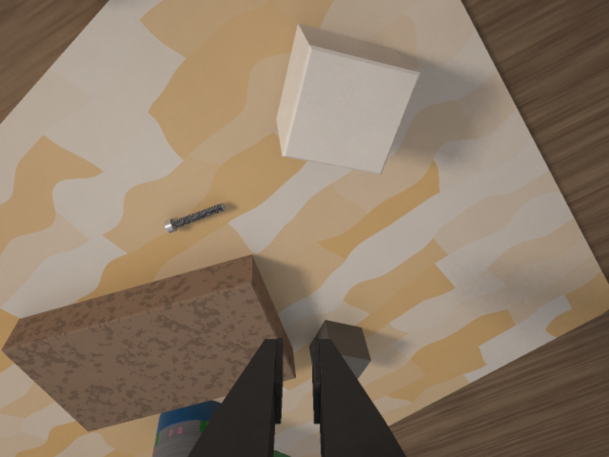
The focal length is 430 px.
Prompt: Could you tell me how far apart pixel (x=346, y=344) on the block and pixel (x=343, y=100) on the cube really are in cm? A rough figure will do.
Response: Approximately 15 centimeters.

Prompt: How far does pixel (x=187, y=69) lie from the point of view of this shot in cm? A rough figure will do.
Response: It's roughly 16 centimeters from the lens.

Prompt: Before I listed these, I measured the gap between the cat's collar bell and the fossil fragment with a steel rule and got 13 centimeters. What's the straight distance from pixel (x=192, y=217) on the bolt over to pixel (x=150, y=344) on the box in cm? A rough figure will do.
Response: I get 7 centimeters.

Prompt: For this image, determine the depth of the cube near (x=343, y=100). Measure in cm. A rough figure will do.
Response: Close to 14 centimeters.

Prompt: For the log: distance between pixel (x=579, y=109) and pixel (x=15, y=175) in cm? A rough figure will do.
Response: I get 25 centimeters.

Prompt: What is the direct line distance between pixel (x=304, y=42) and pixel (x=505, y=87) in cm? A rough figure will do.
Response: It comes to 9 centimeters.

